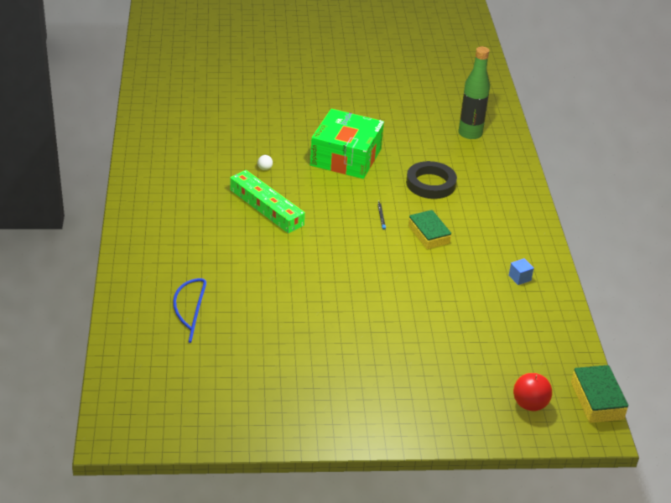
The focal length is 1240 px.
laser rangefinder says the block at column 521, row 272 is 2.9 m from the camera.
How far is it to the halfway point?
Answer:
1.45 m
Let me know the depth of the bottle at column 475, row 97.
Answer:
3.31 m
